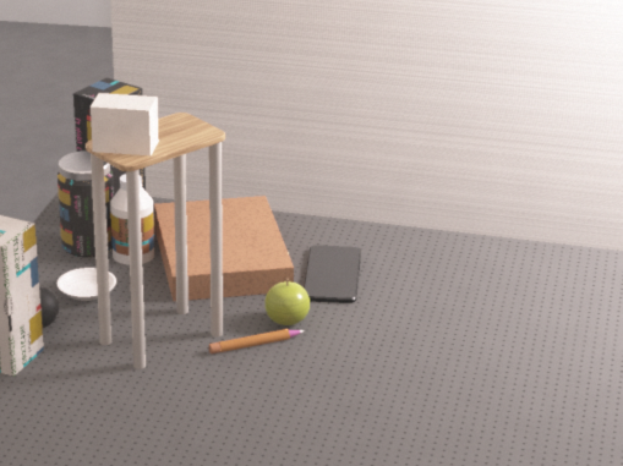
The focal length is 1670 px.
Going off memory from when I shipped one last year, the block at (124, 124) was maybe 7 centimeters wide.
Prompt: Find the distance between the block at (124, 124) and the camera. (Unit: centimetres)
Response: 200 centimeters

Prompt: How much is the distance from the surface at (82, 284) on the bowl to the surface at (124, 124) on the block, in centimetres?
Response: 38 centimeters

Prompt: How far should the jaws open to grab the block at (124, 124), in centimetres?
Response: 8 centimeters

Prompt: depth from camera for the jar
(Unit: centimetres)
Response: 235 centimeters

